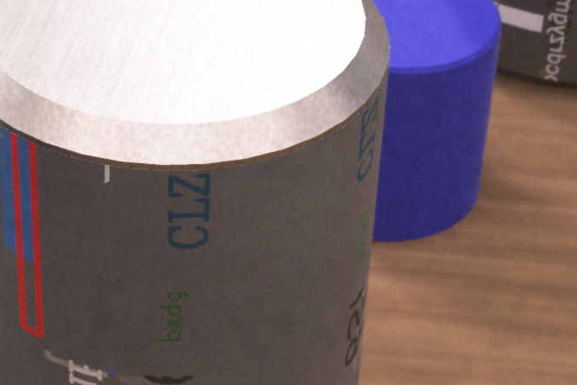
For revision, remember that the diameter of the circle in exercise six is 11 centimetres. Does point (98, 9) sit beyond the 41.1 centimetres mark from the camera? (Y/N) N.
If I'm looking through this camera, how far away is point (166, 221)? 26.9 centimetres.
